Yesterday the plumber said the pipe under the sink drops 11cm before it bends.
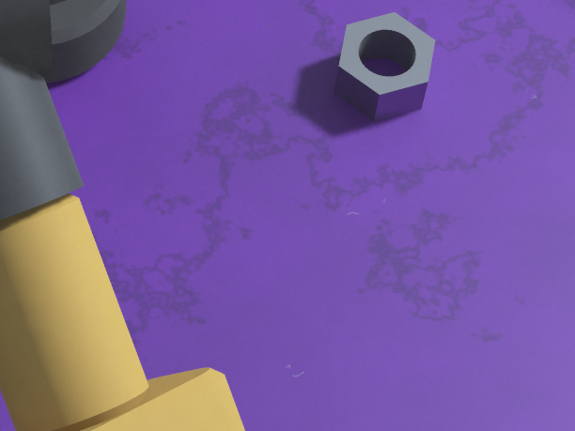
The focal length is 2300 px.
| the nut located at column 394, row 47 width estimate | 4cm |
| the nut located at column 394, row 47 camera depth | 100cm |
